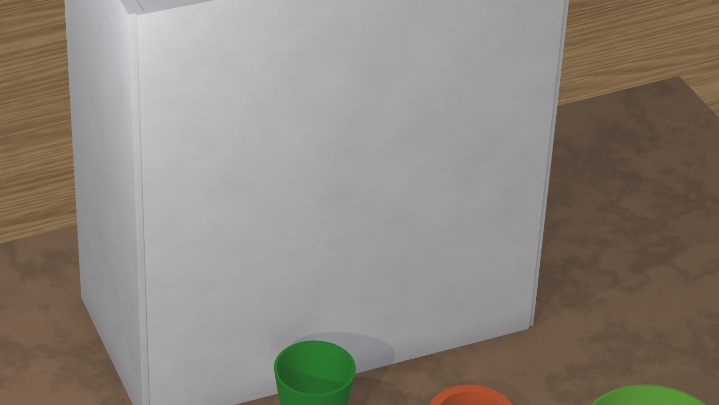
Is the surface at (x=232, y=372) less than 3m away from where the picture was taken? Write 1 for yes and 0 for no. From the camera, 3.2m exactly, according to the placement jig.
0

